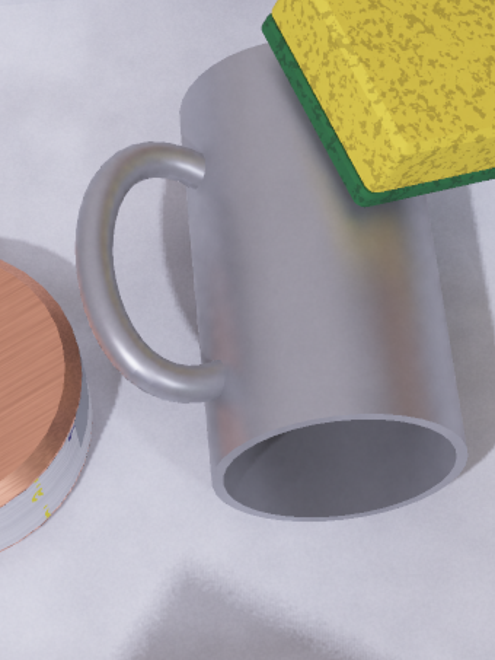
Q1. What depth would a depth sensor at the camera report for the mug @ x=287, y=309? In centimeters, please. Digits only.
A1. 46.5

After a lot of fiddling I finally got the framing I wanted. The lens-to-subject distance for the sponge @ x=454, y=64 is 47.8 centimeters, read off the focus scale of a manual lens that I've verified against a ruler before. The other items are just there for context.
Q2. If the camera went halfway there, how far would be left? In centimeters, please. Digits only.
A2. 23.9

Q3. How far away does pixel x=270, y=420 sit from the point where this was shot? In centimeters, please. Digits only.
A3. 45.4

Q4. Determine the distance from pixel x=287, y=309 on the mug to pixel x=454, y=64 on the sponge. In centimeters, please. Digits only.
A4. 7.9

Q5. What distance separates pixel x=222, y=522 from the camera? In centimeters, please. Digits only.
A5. 50.9

